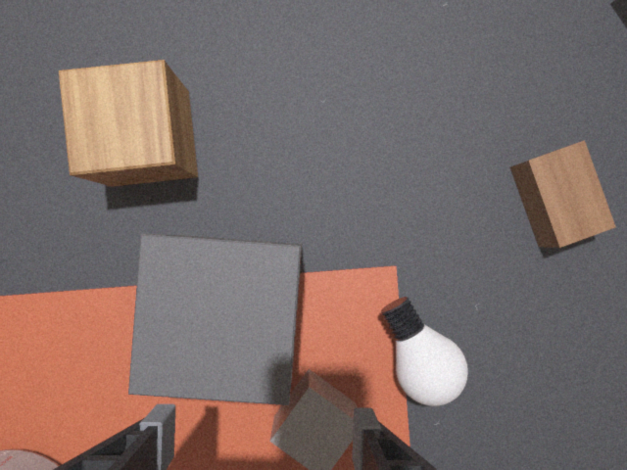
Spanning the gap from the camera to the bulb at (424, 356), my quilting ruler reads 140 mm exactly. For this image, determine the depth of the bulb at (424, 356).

That's given as 140 mm.

